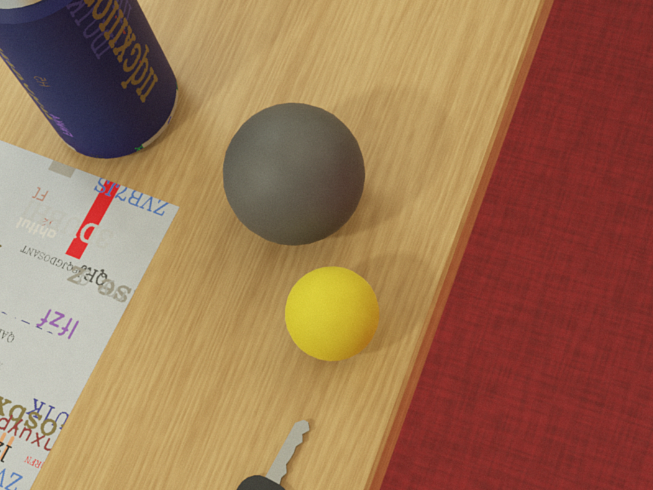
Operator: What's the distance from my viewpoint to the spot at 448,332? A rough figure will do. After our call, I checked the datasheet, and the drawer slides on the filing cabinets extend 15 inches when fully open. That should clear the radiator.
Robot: 59 inches.
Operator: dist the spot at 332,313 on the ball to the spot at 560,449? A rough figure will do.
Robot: 39 inches.
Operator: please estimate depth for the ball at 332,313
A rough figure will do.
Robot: 20 inches.
